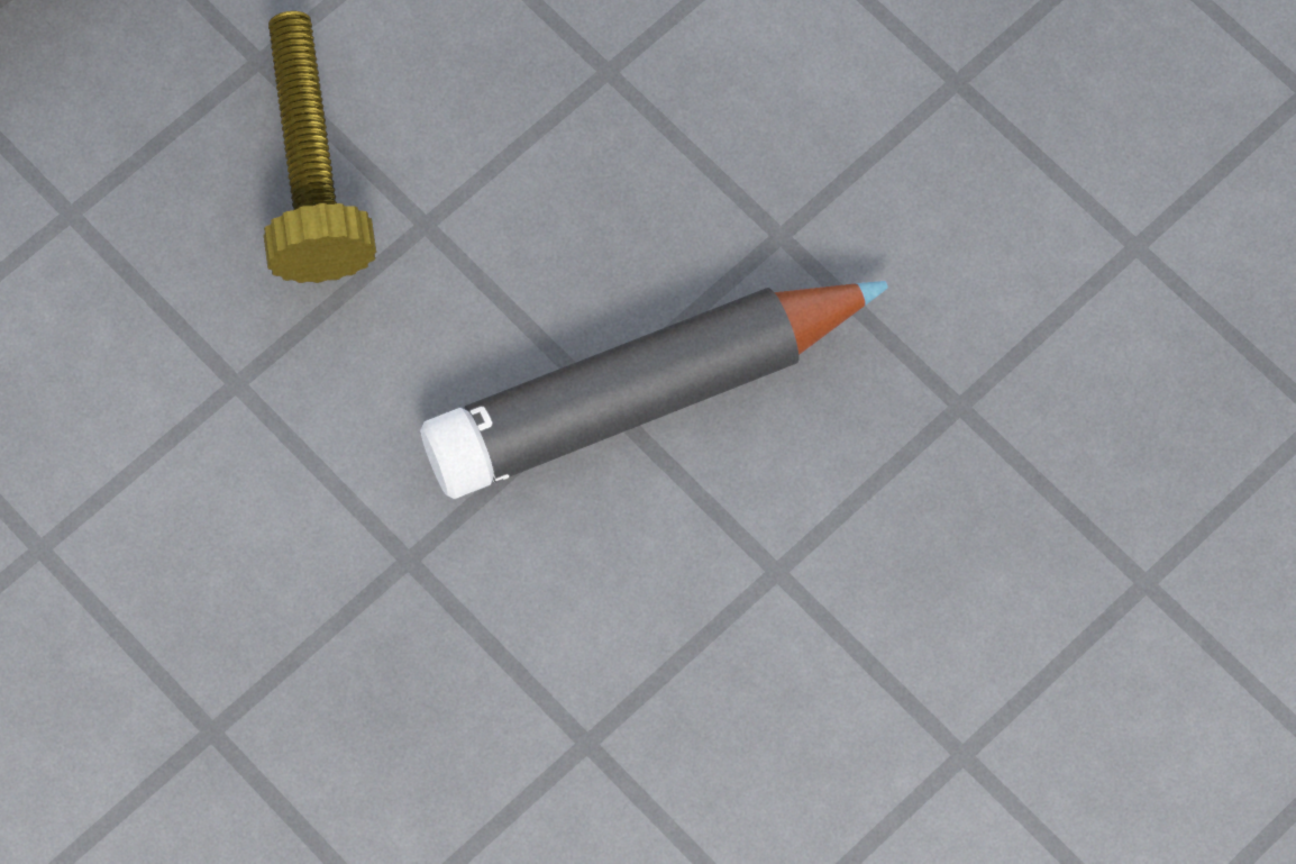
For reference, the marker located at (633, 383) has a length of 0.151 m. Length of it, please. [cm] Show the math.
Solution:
Real size ≈ 15.1 cm (from the question)
No estimate is needed, so the answer is 15.1 cm.
